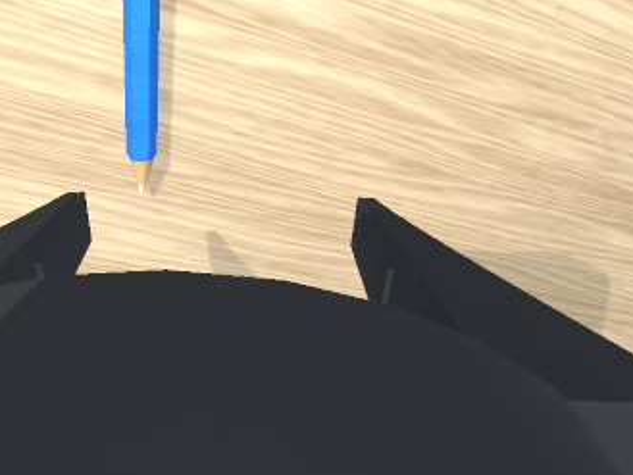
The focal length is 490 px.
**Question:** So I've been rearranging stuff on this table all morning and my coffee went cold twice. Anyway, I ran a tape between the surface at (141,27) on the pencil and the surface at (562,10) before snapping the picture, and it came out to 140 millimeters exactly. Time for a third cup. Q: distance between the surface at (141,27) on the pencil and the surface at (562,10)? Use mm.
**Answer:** 140 millimeters.

